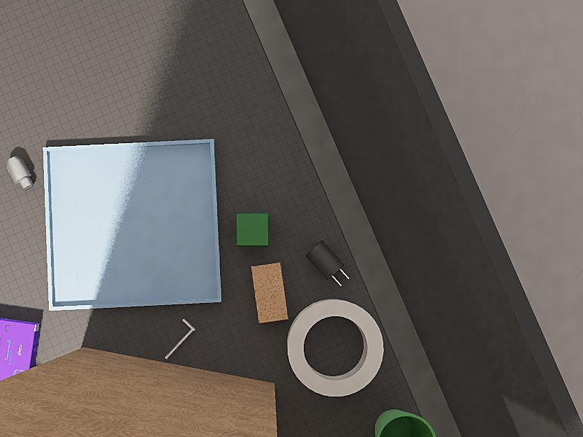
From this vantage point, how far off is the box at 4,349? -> 116.7 cm
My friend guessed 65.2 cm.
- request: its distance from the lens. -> 116.7 cm
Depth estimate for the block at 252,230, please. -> 116.9 cm
